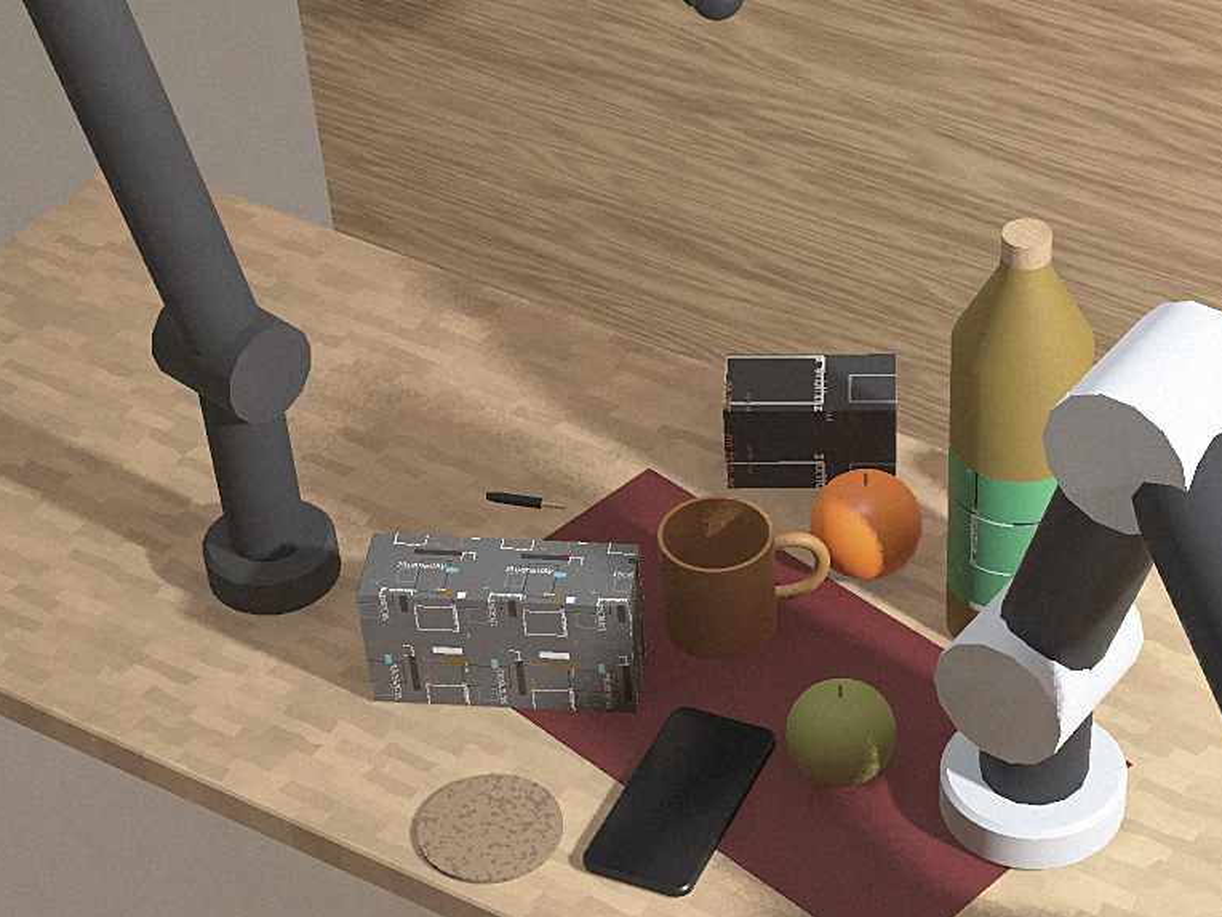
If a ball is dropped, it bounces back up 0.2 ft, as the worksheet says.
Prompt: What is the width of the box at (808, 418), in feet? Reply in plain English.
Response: It's about 0.4 ft across.

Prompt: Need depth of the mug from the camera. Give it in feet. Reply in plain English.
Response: I'd say 6.2 ft.

